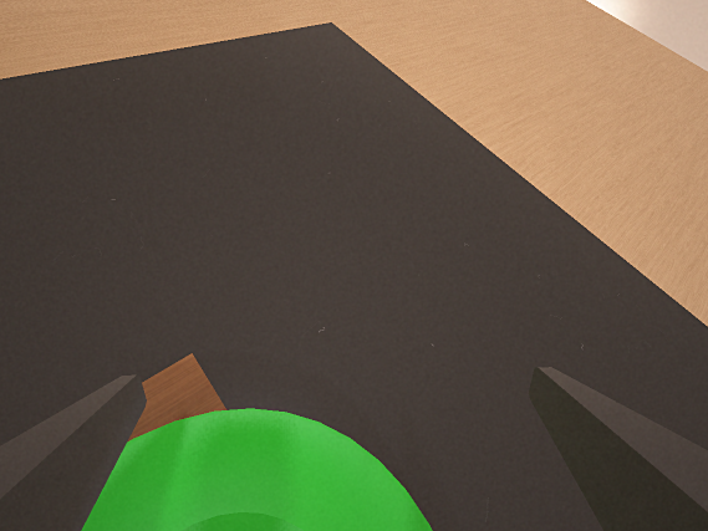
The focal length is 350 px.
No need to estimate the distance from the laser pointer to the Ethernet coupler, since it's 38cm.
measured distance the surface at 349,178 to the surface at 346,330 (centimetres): 15
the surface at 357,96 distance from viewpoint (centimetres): 41
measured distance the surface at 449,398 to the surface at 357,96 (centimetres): 34
